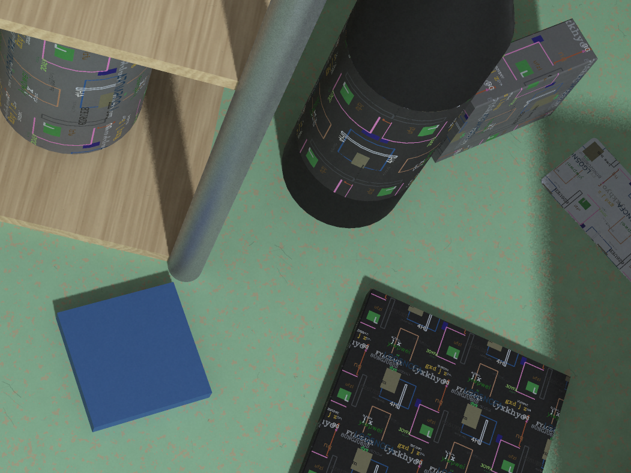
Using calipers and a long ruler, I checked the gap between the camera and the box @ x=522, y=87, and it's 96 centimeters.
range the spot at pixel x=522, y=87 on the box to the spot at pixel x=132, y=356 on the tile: 31.7 centimeters
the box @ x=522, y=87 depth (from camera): 96 centimeters
